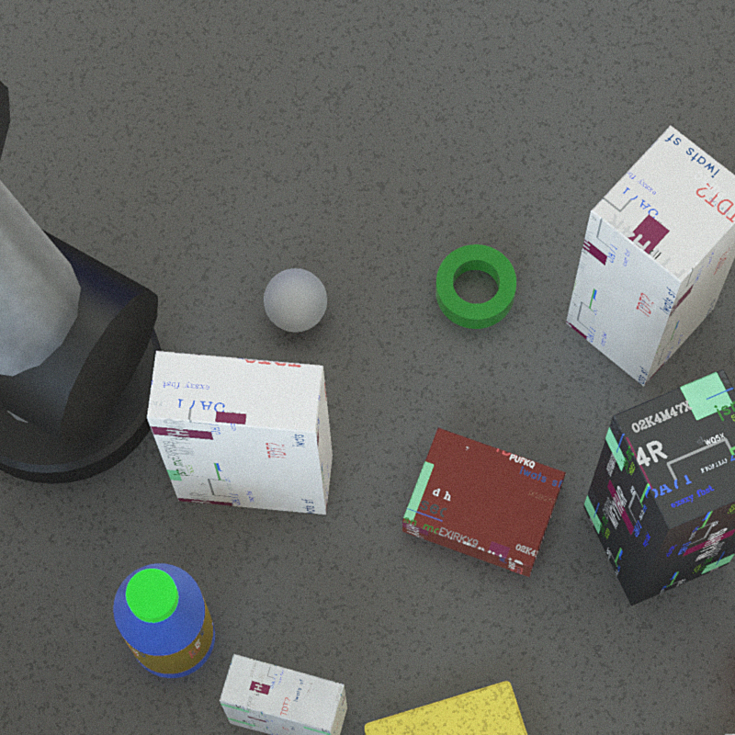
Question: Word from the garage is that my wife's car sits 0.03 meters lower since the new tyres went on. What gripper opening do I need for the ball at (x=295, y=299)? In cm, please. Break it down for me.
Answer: Depth ≈ 141.2 cm
Edges: (267, 286), (323, 314)
Size in pixels = √((323 − 267)² + (314 − 286)²) = 63 px
Focal length ≈ 2120 px
Physical size = depth × size in pixels / focal length = 141.2 × 63 / 2120 = 4.2 cm
